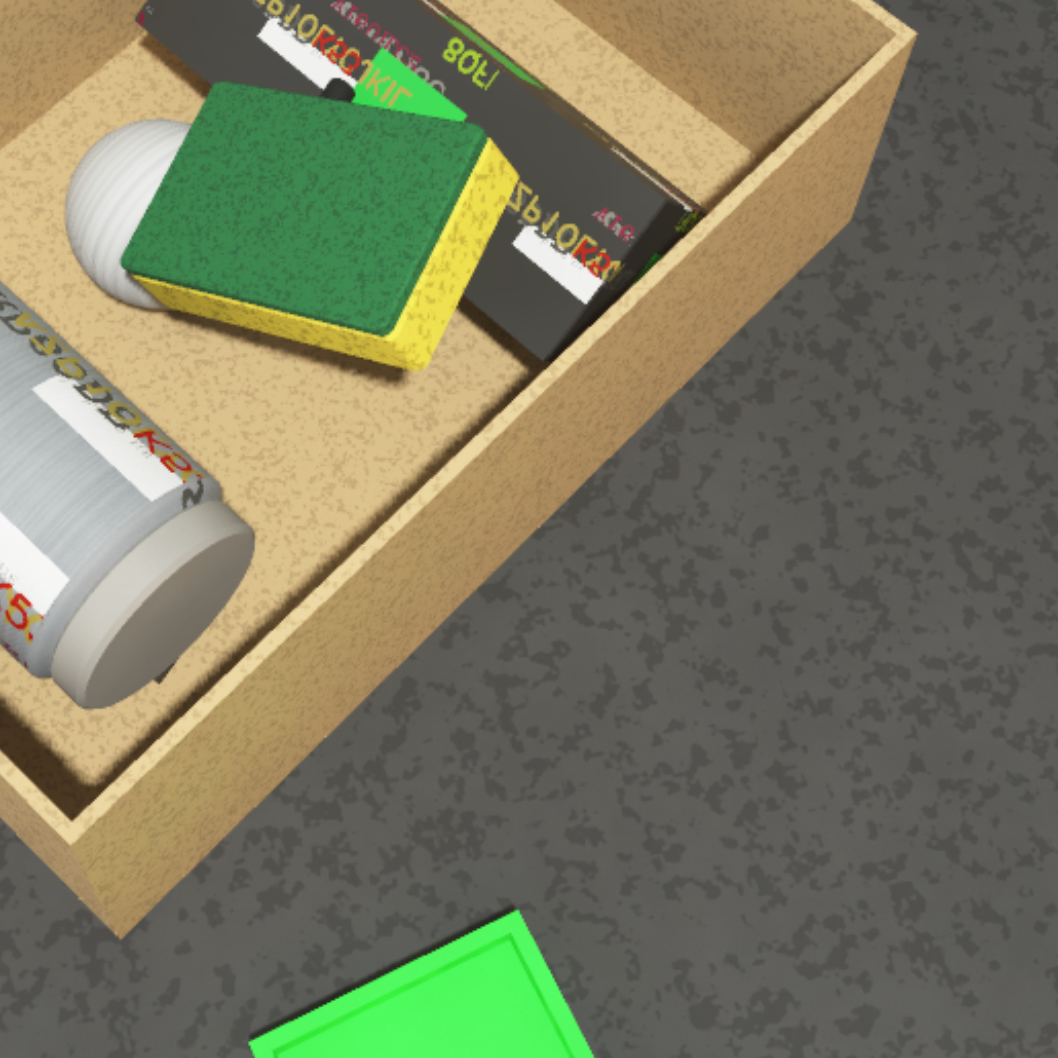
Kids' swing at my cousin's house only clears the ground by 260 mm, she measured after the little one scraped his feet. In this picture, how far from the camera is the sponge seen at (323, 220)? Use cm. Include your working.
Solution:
Physical size ≈ 7.8 cm
Endpoints: (287, 338), (348, 103)
Size in pixels = √((348 - 287)² + (338 - 103)²) = 243 px
Focal length ≈ 2210 px
Distance = focal length · physical size / size in pixels = 2210 · 7.8 / 243 = 70.9 cm
